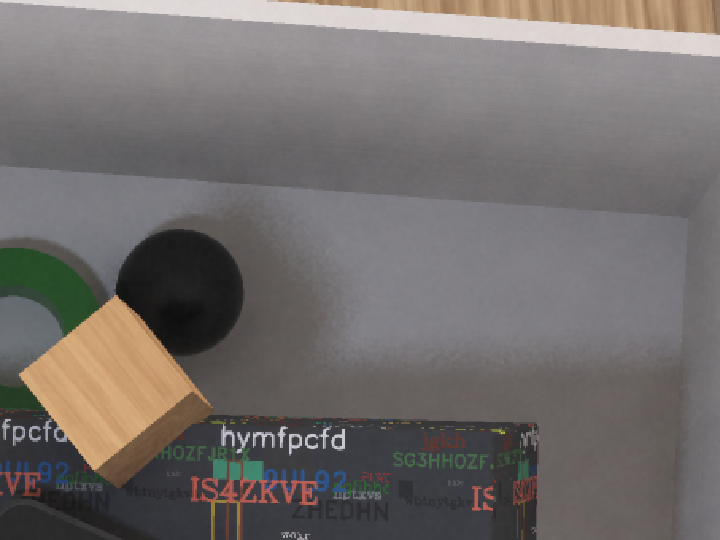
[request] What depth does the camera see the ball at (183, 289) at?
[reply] 157 cm
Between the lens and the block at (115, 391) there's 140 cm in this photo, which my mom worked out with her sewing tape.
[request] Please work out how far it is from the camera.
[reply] 140 cm
